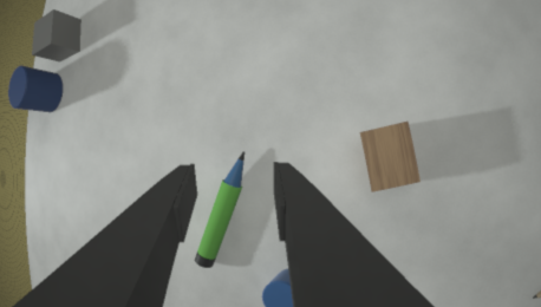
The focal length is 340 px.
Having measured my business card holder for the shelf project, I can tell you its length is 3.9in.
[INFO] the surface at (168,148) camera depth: 10.5in
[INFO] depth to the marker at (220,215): 9.2in
